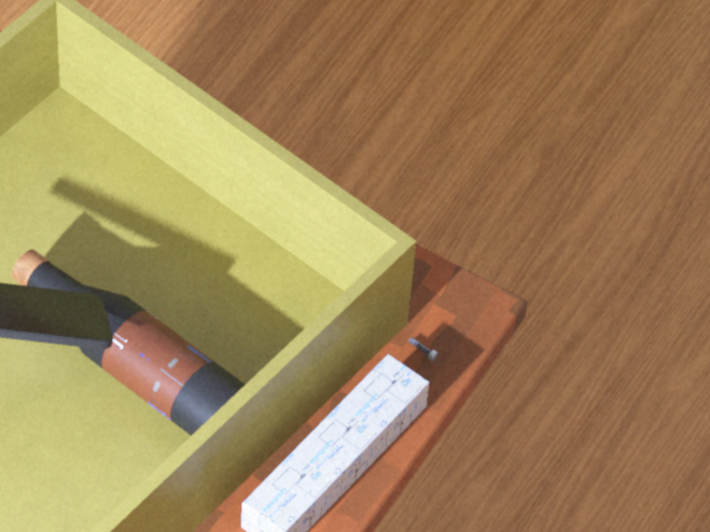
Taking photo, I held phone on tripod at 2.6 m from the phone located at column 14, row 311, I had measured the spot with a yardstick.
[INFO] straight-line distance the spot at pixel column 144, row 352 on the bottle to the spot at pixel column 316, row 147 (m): 1.3
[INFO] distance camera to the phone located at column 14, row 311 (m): 2.6
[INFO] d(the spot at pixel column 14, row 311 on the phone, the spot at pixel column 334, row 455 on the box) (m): 0.28
